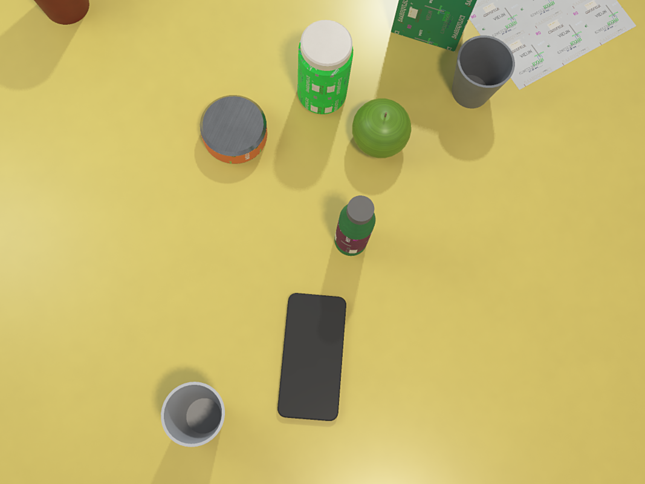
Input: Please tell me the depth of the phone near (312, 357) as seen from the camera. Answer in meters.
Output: 0.846 m.
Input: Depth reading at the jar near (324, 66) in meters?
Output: 0.817 m.
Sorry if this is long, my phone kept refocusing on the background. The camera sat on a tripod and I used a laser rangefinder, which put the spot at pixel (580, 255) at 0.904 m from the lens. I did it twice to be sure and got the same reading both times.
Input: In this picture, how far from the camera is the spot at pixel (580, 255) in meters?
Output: 0.904 m.
